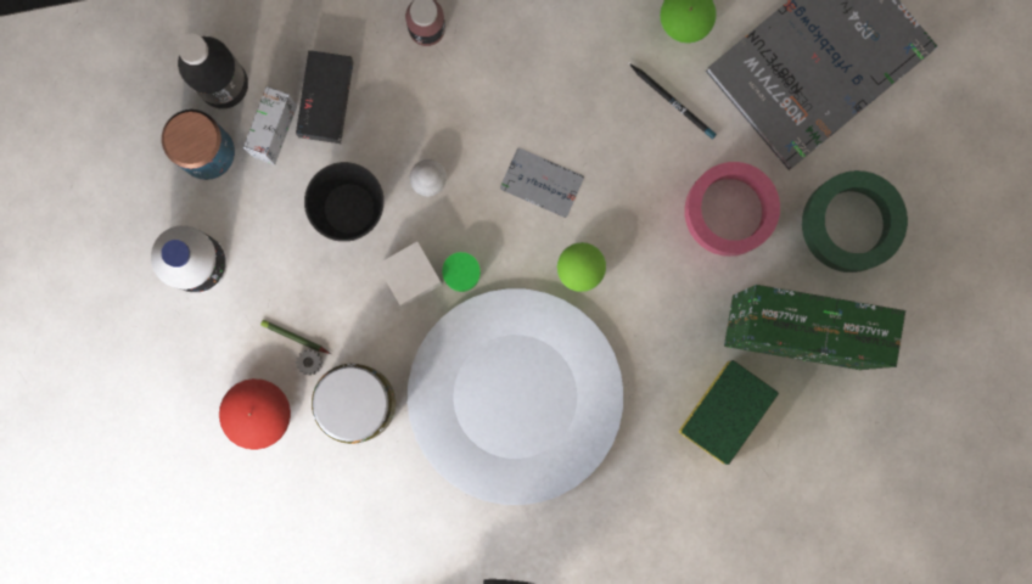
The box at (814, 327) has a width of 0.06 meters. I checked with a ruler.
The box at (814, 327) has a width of 0.06 meters.
